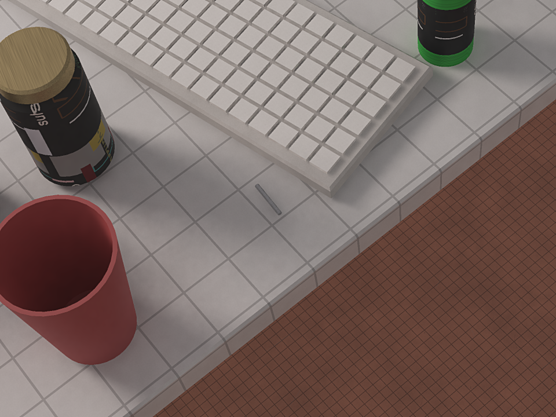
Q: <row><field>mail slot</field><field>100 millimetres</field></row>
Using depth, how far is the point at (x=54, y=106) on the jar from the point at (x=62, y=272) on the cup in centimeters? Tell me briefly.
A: 11.3 cm or so.
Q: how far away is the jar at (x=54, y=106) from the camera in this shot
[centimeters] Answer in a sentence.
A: It's roughly 76.8 cm from the lens.
